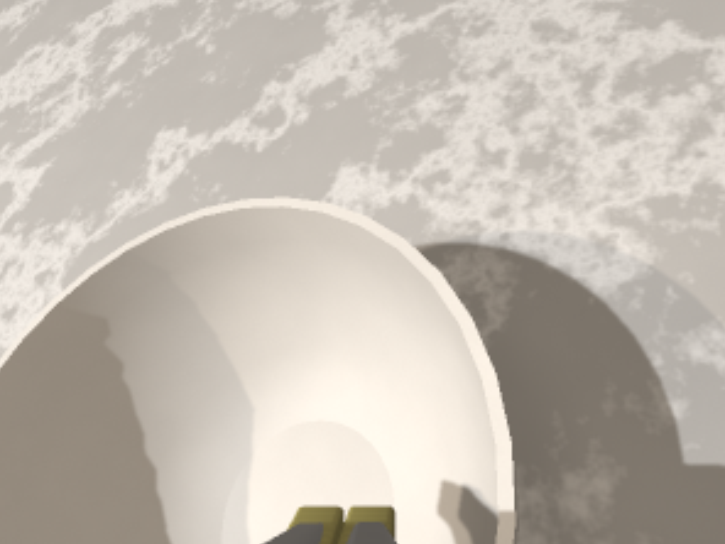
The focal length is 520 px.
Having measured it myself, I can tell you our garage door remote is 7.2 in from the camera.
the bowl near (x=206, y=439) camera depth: 7.5 in
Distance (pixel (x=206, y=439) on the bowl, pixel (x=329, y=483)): 2 in
